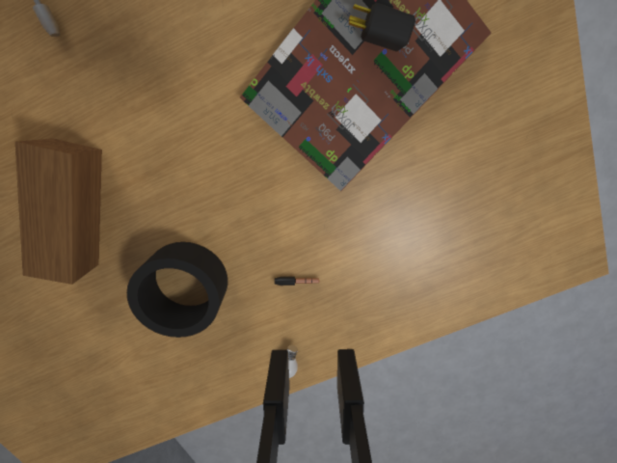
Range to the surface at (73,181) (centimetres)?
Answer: ~30.2 cm.
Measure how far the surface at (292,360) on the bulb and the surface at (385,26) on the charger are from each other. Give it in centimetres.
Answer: ~38.2 cm.
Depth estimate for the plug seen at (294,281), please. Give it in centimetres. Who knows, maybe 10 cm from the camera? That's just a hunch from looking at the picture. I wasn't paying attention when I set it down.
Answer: ~38.5 cm.
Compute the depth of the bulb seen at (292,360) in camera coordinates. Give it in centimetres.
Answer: ~41.4 cm.
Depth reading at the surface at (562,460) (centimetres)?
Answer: ~170.4 cm.
